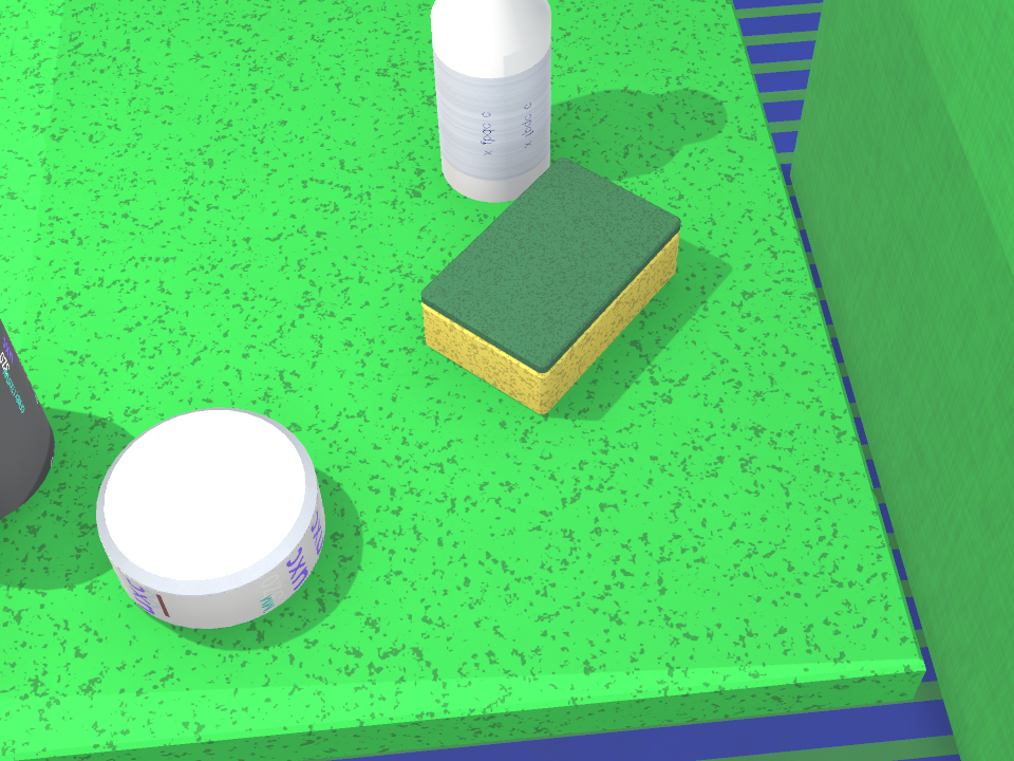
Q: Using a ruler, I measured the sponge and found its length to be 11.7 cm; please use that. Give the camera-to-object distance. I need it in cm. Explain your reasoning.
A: Real size = 11.7 cm (as stated)
Endpoints: (468, 370), (629, 193)
Size in the image = √((629 - 468)² + (370 - 193)²) = 239 px
Focal length ≈ 1480 px
Depth = focal length × real size / size in the image = 1480 × 11.7 / 239 = 72.5 cm
